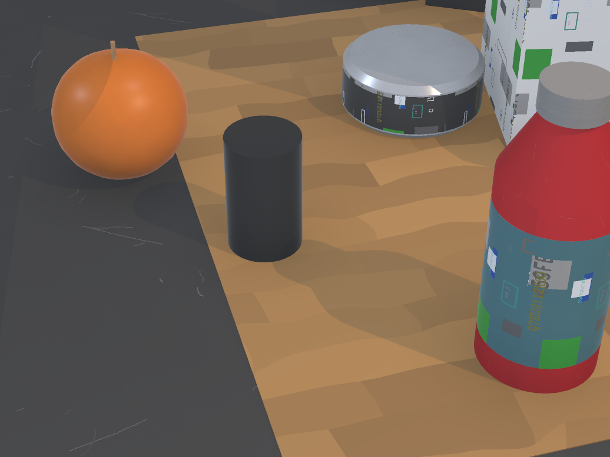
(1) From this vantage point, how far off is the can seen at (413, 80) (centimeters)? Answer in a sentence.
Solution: Its depth is about 66.5 centimetres.
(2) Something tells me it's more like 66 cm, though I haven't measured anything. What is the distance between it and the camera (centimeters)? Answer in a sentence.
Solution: I'd say 66.5 centimetres.
